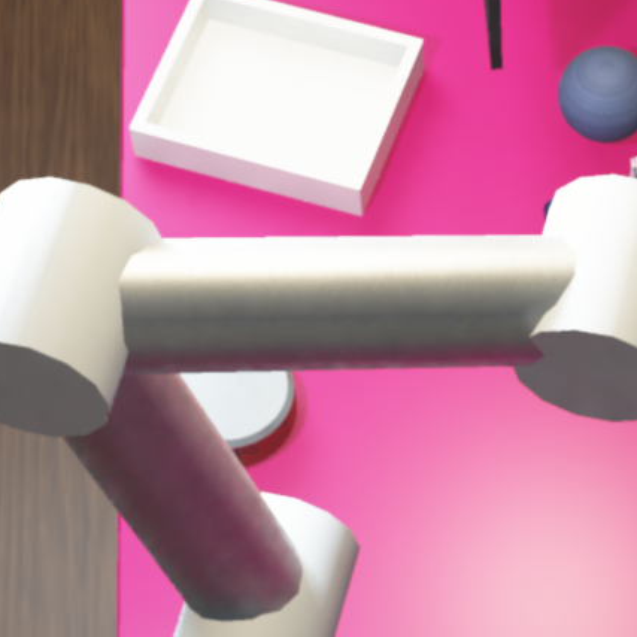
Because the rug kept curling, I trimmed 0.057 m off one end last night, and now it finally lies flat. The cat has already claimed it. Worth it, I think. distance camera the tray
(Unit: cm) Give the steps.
True size ≈ 17.2 cm
Opposite edges: (160, 66), (397, 129)
Apparent size = √((397 − 160)² + (129 − 66)²) = 245 px
Focal length ≈ 3190 px
Distance = focal length × true size / apparent size = 3190 × 17.2 / 245 = 224.0 cm
